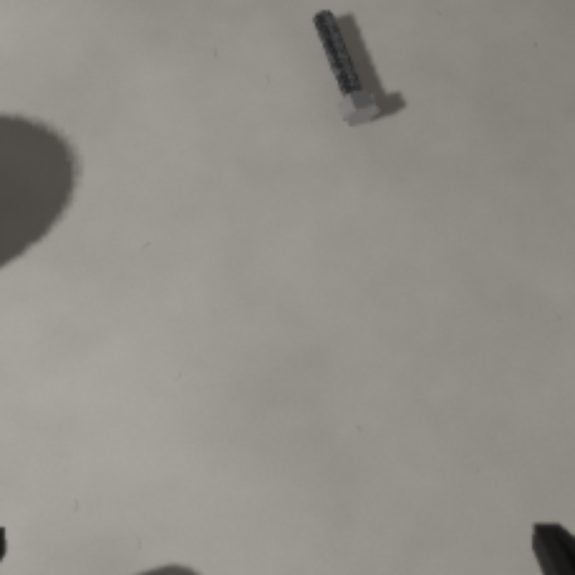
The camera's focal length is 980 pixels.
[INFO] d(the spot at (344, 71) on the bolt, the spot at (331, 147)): 2.8 cm
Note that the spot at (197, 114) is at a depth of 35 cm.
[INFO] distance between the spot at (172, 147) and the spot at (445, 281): 10.6 cm
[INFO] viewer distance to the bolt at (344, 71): 35 cm
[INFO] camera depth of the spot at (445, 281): 33.5 cm
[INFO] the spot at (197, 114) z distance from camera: 35 cm
